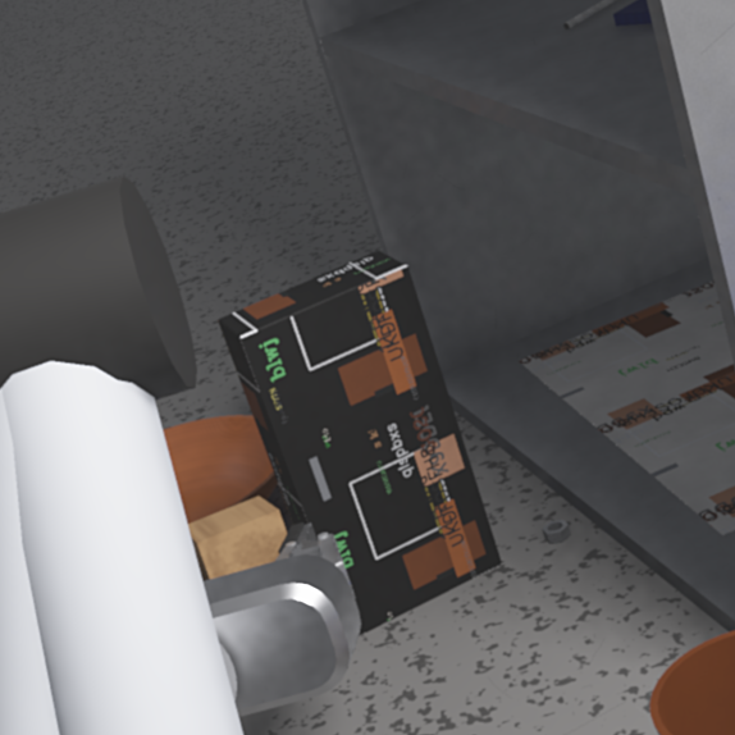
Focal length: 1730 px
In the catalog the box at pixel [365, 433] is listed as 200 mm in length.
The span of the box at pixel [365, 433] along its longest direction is 200 mm.
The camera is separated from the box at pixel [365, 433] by 954 mm.
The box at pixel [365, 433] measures 105 mm across.
